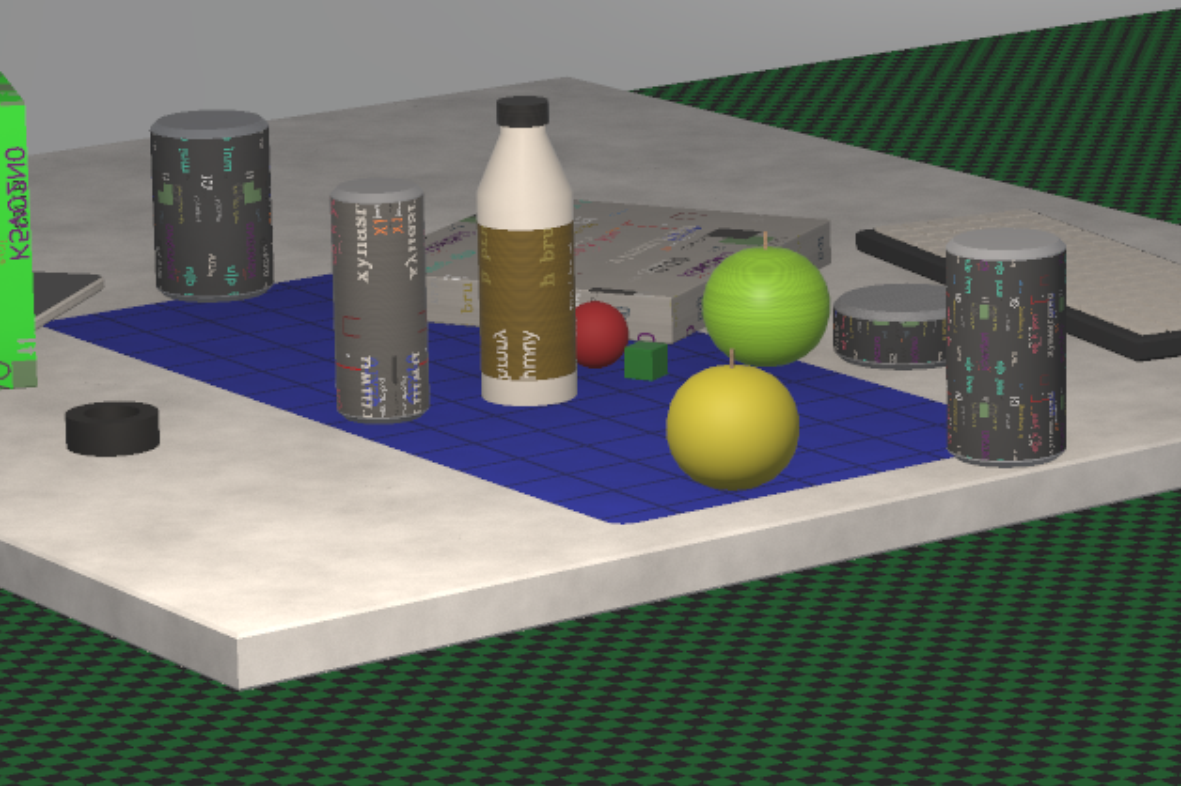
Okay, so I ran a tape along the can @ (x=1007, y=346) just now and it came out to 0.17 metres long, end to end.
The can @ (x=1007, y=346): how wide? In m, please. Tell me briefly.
0.08 metres

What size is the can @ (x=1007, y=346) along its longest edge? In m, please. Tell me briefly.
0.17 metres end to end.

